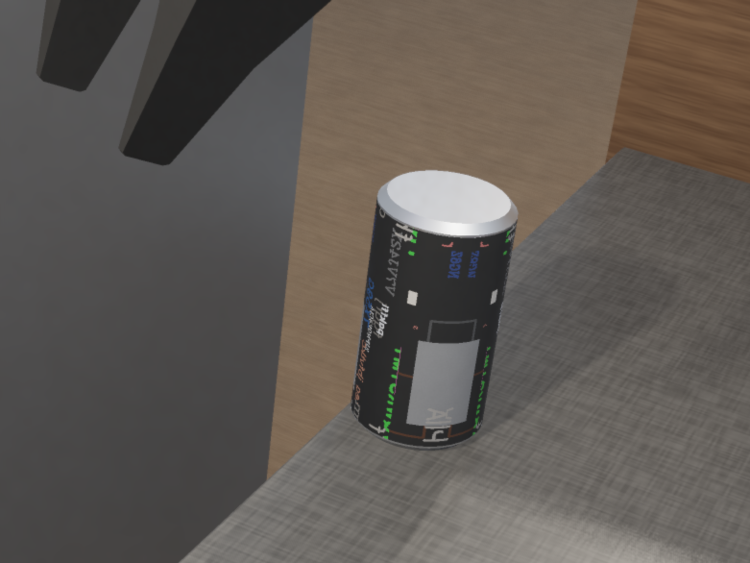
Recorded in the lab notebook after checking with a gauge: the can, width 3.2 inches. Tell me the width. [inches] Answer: 3.2 inches
